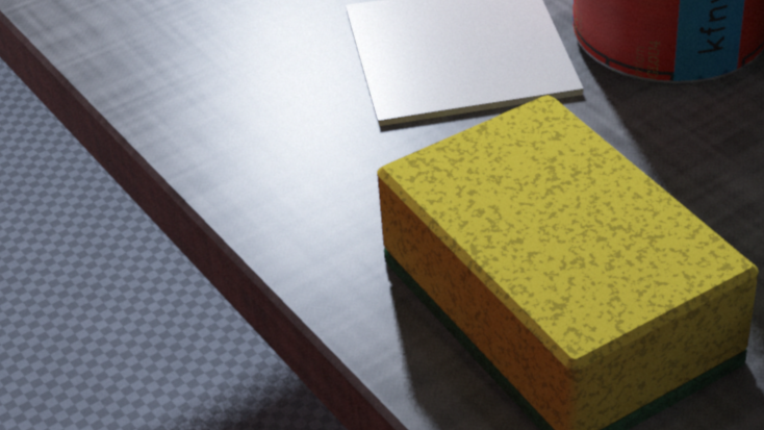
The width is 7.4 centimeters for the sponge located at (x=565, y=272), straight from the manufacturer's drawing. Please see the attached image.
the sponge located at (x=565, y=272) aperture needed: 7.4 centimeters.
